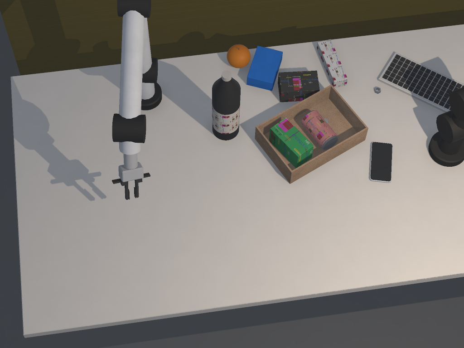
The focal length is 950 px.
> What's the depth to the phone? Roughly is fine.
I'd say 10 ft.
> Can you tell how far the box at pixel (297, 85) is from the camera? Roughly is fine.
Estimated at 10 ft.
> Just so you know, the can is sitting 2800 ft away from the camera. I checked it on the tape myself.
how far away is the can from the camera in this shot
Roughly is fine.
That 2800 ft doesn't fit this picture. I'd estimate 10 ft.
